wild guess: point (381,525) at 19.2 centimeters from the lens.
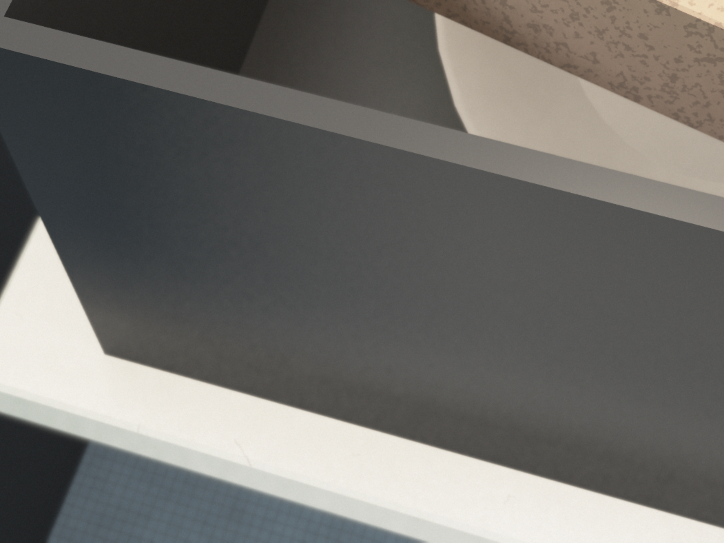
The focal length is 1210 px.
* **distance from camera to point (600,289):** 26.1 centimeters
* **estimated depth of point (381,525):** 39.9 centimeters
